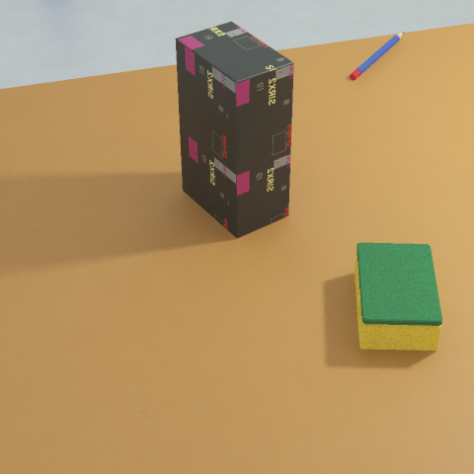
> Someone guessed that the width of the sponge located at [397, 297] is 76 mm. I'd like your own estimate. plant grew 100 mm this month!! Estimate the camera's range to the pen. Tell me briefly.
Maybe 1232 mm.
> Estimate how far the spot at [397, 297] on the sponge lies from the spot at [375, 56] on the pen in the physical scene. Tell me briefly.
approx 472 mm
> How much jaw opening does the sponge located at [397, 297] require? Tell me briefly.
68 mm or so.
